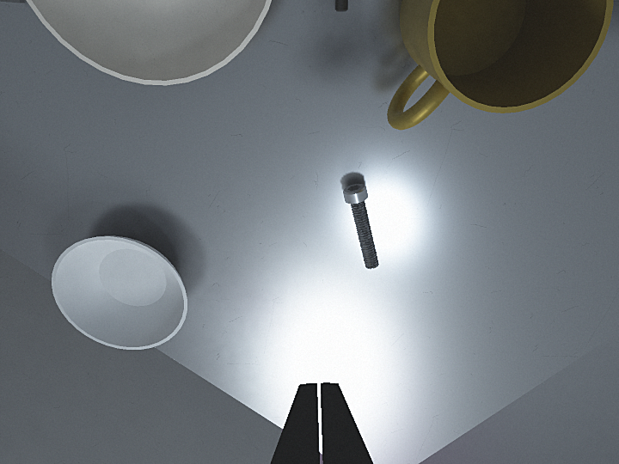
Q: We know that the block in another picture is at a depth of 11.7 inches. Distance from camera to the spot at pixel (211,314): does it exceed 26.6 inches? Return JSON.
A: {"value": false}
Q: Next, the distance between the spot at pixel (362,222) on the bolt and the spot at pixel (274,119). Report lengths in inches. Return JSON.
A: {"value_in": 4.1}
